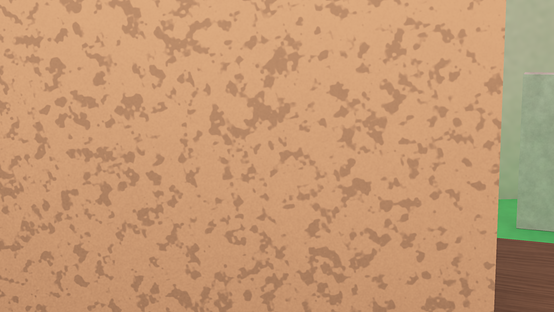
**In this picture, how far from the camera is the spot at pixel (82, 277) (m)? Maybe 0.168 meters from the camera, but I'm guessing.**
About 0.172 meters.

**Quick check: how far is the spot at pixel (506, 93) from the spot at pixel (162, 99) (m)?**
About 3.757 meters.

